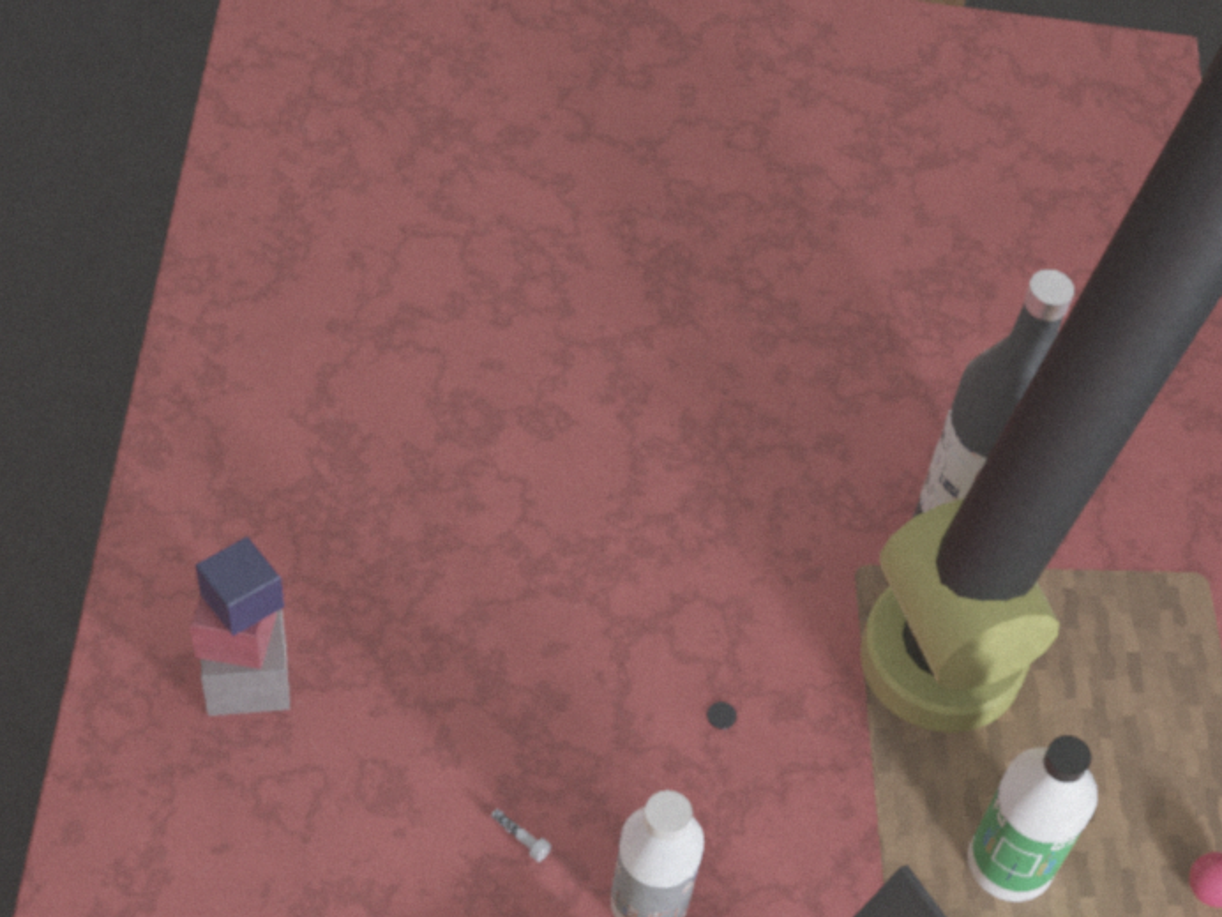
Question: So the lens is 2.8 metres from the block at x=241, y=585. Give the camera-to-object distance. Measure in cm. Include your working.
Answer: Depth ≈ 280.0 cm, as given
So the depth is 280.0 cm.
